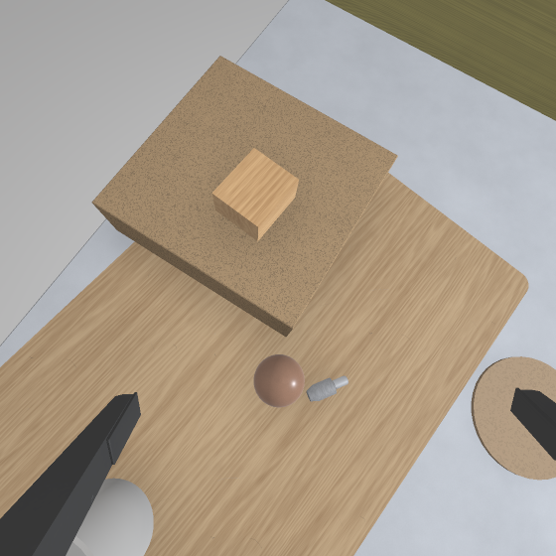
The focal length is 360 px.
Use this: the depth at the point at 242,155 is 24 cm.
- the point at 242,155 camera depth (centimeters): 24
